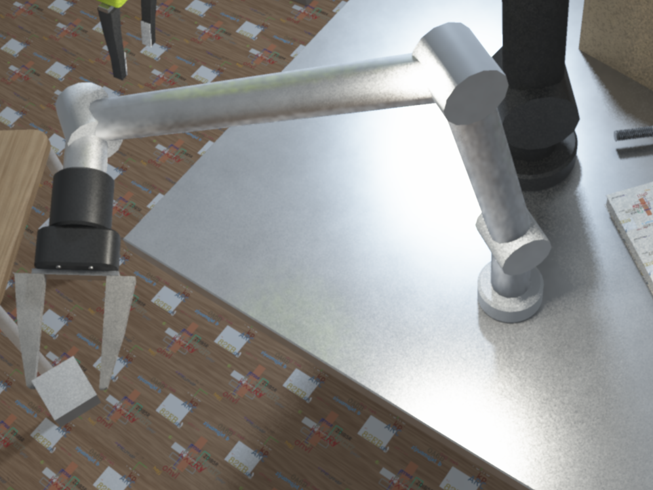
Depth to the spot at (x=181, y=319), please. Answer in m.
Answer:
approx. 2.138 m
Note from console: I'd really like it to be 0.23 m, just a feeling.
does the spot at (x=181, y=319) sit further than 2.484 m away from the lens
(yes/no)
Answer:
no
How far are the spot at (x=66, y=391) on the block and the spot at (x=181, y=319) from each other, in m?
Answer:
approx. 1.201 m
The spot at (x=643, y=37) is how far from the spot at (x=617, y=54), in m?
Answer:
approx. 0.067 m
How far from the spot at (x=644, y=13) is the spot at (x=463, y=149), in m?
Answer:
approx. 0.521 m
